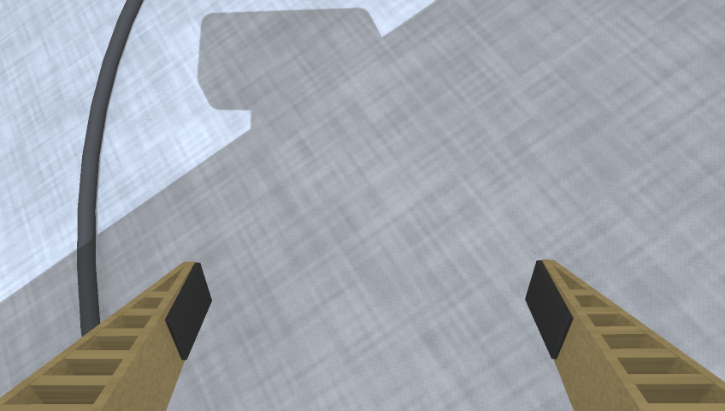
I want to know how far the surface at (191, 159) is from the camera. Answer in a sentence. The z-distance from the camera to the surface at (191, 159) is 14.4 centimetres.
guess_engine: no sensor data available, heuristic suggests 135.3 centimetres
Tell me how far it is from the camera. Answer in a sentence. Relative to the camera, the surface at (191, 159) sits at a depth of 14.4 centimetres.
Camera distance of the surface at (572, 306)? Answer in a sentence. In camera coordinates, the surface at (572, 306) has a depth of 8.1 centimetres.
